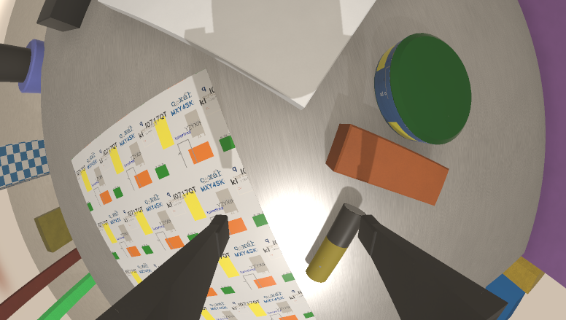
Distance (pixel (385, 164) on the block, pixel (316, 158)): 5.2 centimetres
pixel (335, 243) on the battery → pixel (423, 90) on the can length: 12.9 centimetres
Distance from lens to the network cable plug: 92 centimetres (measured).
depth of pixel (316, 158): 15.7 centimetres
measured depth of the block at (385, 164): 12.8 centimetres
